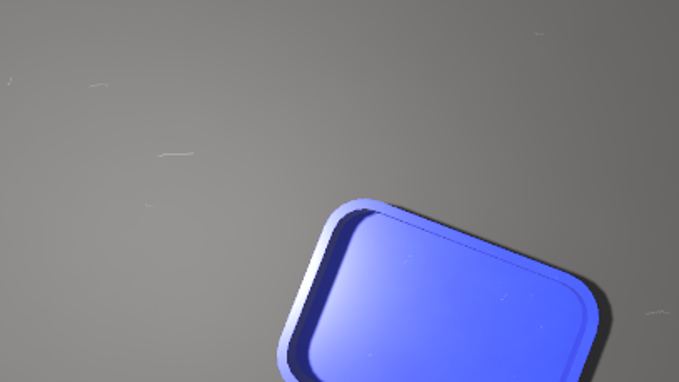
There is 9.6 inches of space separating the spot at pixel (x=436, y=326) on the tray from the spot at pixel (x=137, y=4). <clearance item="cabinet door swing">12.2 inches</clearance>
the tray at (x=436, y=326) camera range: 12.9 inches
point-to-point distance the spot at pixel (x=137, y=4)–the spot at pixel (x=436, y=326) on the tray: 9.6 inches
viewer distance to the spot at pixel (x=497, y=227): 13 inches
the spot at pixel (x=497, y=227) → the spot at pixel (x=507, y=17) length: 4.3 inches
